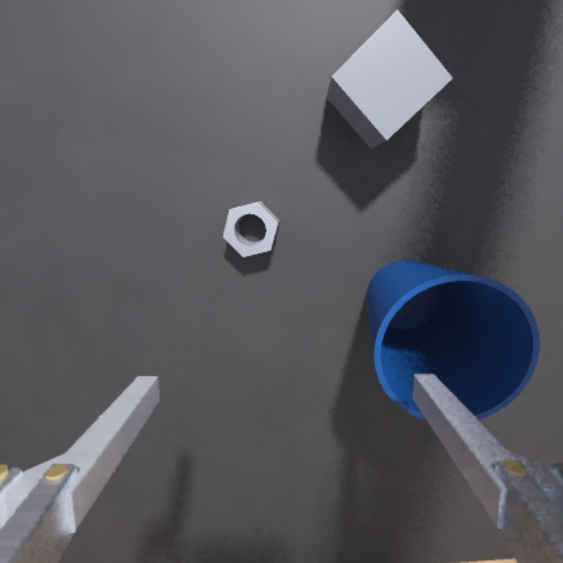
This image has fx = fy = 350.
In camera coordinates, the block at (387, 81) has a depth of 0.18 m.
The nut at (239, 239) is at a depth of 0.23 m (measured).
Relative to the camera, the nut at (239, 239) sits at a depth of 0.23 m.
